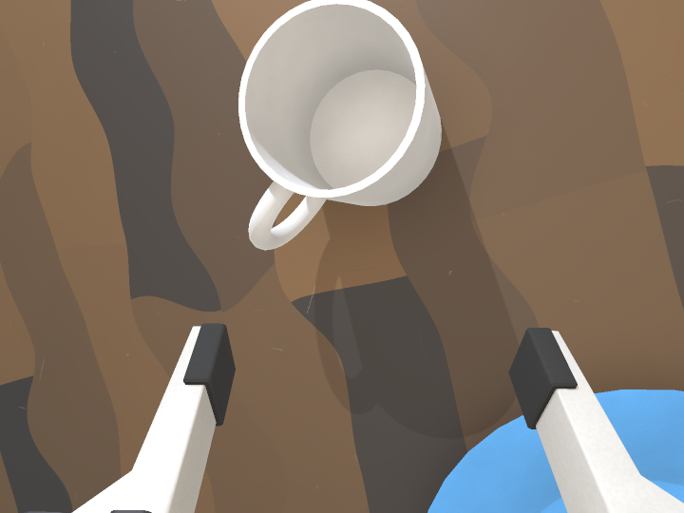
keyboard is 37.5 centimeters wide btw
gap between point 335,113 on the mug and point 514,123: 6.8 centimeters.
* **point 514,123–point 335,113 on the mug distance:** 6.8 centimeters
